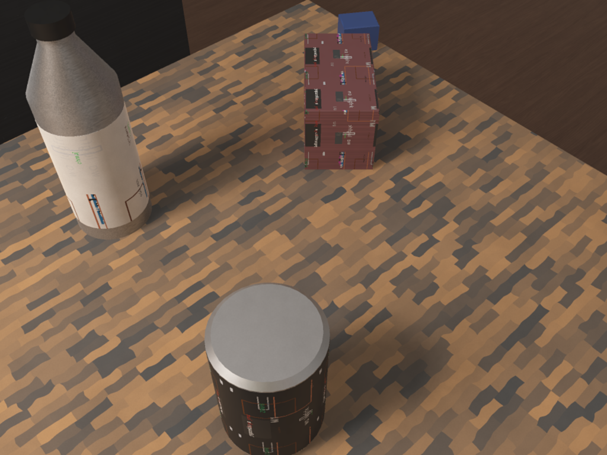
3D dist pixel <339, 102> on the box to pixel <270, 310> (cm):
25.2
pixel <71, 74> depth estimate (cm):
43.8
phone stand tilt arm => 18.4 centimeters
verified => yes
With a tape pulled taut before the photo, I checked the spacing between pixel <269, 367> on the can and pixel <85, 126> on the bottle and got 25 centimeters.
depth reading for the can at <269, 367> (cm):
38
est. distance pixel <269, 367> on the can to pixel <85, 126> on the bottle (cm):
25
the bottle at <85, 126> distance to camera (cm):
49.3
